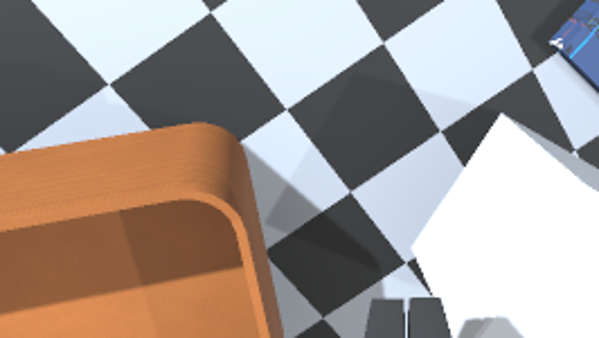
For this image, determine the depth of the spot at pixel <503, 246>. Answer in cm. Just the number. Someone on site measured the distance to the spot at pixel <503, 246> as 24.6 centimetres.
24.6
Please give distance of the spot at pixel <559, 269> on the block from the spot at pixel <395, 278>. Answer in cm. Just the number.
11.4
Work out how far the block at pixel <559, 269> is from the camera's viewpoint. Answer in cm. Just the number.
22.8
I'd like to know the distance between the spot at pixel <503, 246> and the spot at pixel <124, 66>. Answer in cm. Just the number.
18.1
